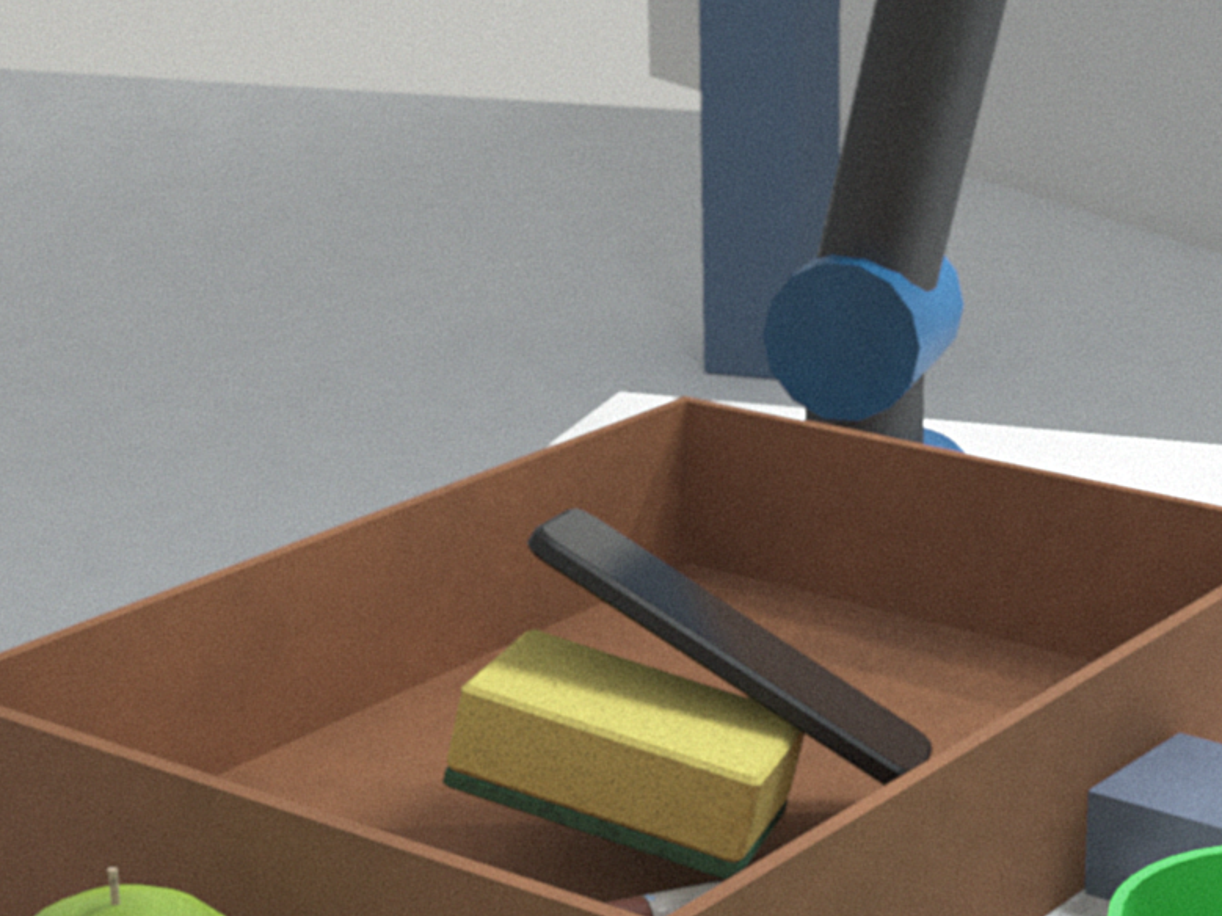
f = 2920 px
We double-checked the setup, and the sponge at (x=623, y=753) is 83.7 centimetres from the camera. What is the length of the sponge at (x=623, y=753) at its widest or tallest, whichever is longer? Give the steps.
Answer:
Distance from the camera = 83.7 cm (as stated)
Opposite edges: (460, 697), (787, 805)
Span in pixels = sqrt((787 - 460)^2 + (805 - 697)^2) = 344 px
Physical span = distance from the camera * span in pixels / focal length = 83.7 * 344 / 2920 = 9.9 cm
